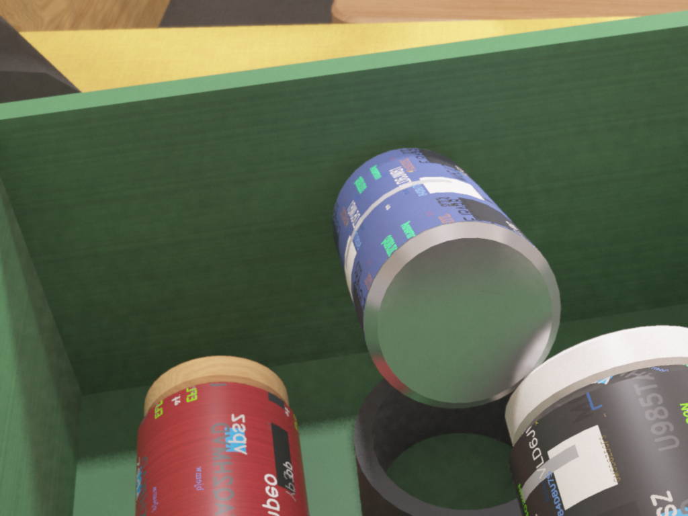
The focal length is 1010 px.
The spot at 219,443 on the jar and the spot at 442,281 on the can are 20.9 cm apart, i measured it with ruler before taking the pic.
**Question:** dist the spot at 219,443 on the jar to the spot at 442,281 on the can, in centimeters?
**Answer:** 20.9 cm

